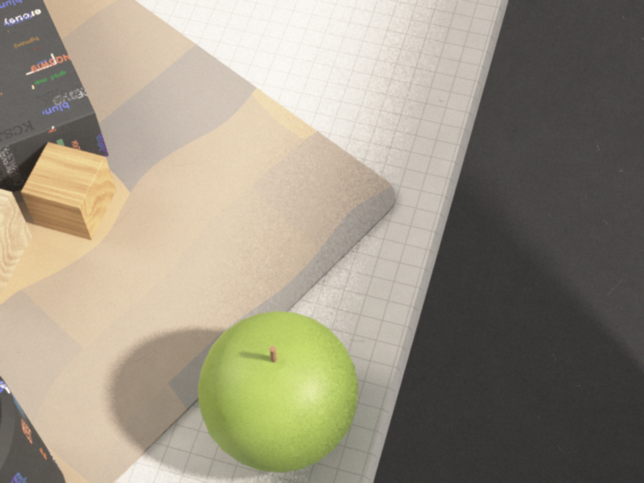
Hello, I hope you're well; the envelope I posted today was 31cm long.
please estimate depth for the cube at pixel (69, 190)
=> about 52.5cm
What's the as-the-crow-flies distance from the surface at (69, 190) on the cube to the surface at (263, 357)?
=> about 13.9cm
